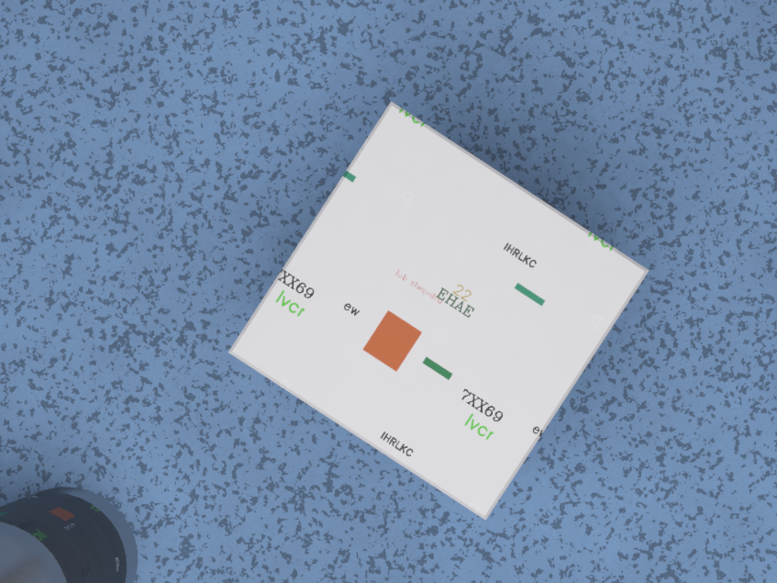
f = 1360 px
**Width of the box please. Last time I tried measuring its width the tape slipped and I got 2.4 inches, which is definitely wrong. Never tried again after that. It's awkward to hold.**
2.9 inches

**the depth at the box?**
12.7 inches

